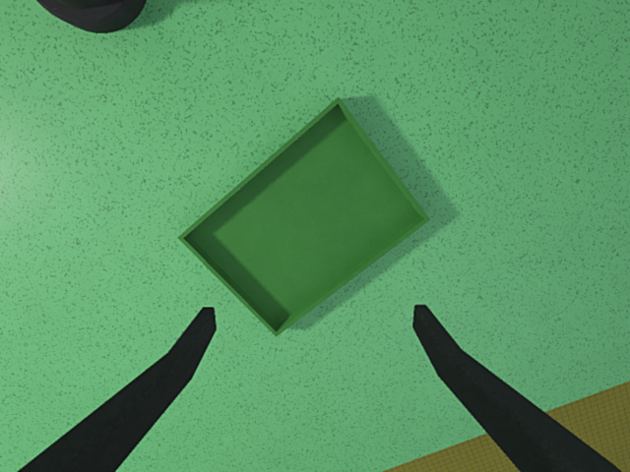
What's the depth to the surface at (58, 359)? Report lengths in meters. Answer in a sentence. The surface at (58, 359) is at a depth of 0.353 meters.
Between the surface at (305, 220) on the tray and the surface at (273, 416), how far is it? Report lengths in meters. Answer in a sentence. A straight line from the surface at (305, 220) on the tray to the surface at (273, 416) would be 0.233 meters long.
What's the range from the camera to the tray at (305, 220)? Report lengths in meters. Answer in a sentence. The depth at the tray at (305, 220) is 0.316 meters.
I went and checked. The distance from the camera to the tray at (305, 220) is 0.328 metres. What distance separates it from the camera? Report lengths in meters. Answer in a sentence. The range from the camera to the tray at (305, 220) is 0.328 meters.
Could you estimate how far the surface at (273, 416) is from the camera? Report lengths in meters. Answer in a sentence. The camera is separated from the surface at (273, 416) by 0.395 meters.
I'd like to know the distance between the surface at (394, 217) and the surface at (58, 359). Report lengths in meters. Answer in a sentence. Taking depth into account, the surface at (394, 217) and the surface at (58, 359) are 0.393 meters apart.
